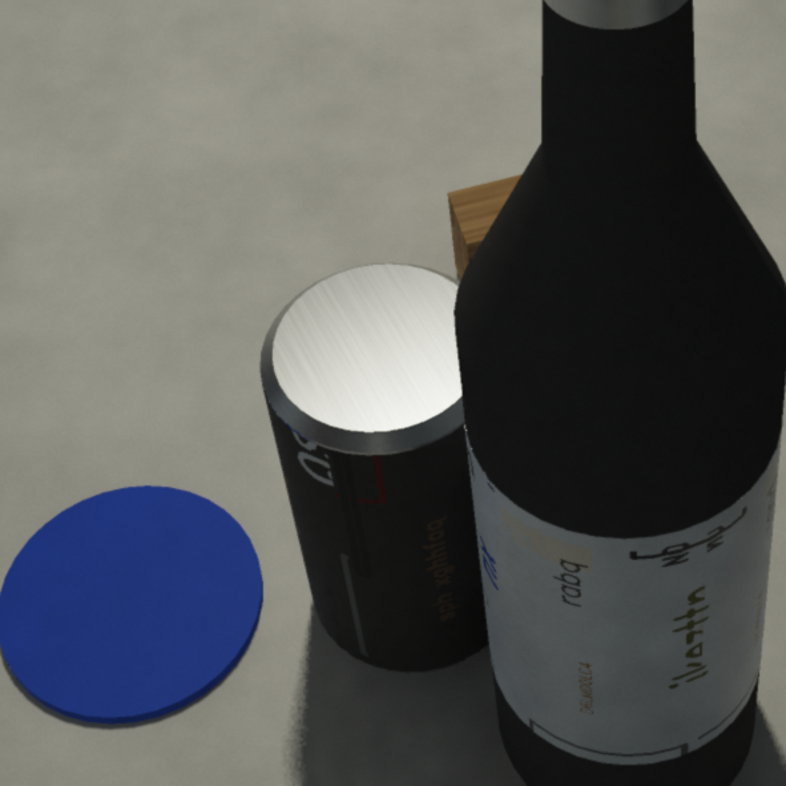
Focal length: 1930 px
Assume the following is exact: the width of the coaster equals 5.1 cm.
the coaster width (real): 5.1 cm.
